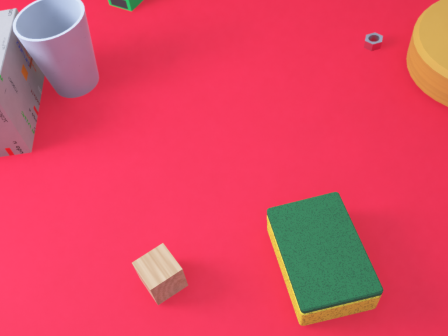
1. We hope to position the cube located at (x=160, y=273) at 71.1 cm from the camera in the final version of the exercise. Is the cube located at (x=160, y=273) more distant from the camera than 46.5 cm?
No
